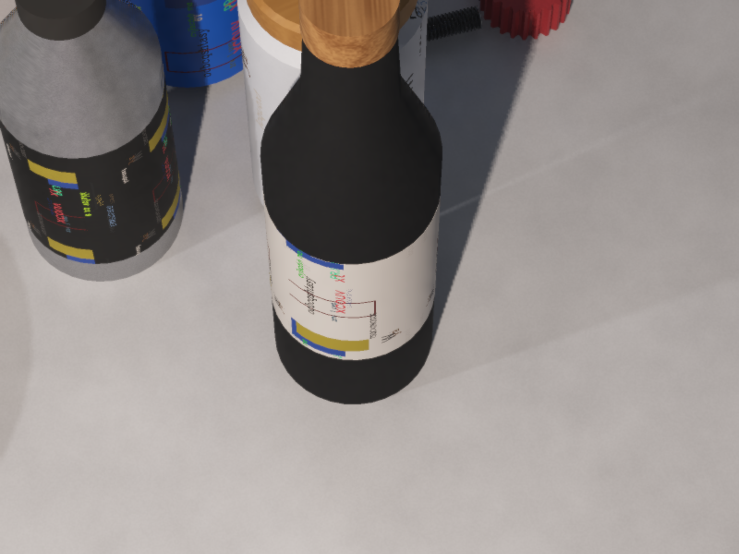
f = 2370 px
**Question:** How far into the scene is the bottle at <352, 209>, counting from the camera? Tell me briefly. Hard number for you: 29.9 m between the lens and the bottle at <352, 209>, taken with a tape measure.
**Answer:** Roughly 29.9in. The 29.9 m figure must have the wrong number or unit.

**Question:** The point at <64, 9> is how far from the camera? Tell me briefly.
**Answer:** I'd say 30.6in.

